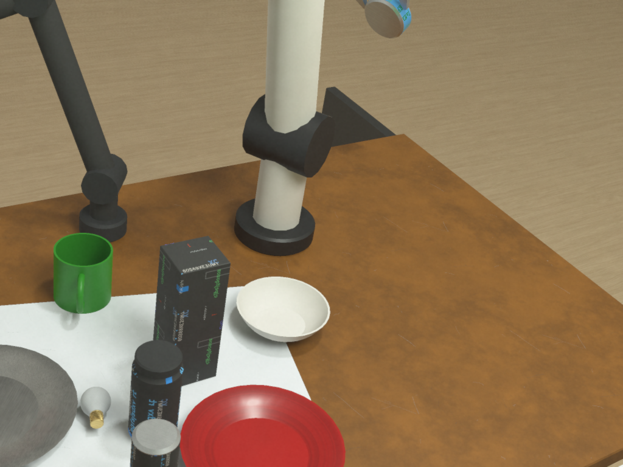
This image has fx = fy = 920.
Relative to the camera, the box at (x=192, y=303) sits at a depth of 1.183 meters.
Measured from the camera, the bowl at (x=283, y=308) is 1.429 meters away.
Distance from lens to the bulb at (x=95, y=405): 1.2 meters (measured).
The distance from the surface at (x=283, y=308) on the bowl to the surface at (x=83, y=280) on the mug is 0.319 meters.
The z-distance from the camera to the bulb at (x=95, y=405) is 1.2 meters.
